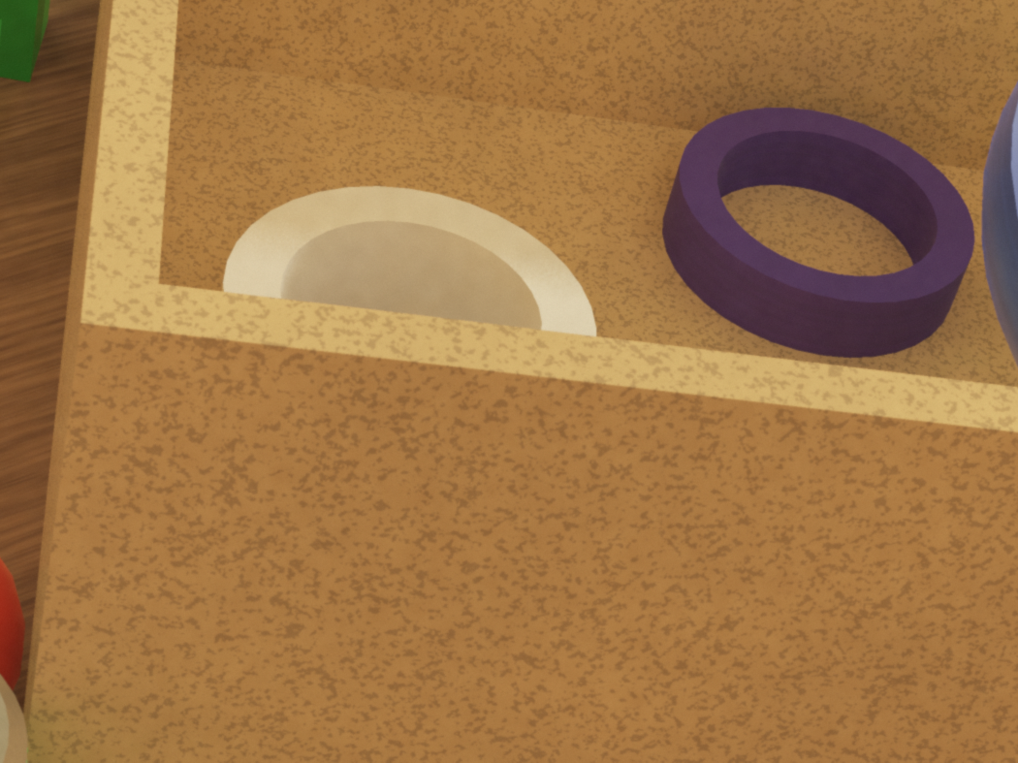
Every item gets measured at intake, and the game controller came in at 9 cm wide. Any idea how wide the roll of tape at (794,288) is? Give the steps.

Distance from the camera ≈ 88.3 cm
Edge pixels: (673, 185), (961, 281)
Apparent size = √((961 - 673)² + (281 - 185)²) = 304 px
Focal length ≈ 2700 px
True size = distance from the camera × apparent size / focal length = 88.3 × 304 / 2700 = 9.9 cm
